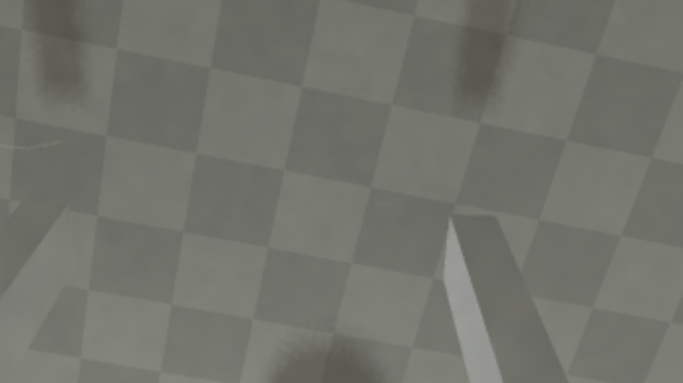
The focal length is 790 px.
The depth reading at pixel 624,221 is 15 centimetres.
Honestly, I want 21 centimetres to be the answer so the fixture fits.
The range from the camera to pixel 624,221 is 15 centimetres.
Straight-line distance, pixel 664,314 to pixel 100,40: 12 centimetres.
